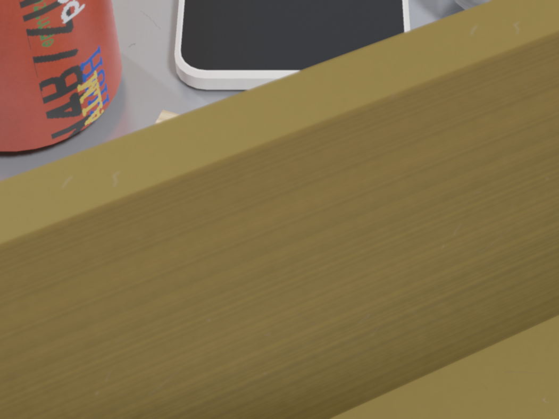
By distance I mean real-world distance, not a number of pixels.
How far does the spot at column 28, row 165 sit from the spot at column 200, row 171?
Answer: Roughly 167 mm in a straight line.
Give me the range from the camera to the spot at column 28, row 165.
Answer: That's 385 mm.
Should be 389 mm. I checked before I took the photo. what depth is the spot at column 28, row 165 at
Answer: Depth: 389 mm.
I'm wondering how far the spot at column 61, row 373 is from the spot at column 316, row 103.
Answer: 76 mm
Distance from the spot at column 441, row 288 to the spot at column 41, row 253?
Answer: Straight line: 113 mm.
